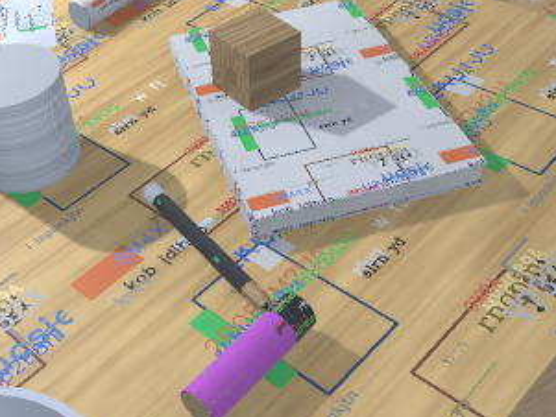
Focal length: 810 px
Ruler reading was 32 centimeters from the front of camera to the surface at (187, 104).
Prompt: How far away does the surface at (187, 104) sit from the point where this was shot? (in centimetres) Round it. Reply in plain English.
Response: It's 32 centimeters, as stated.

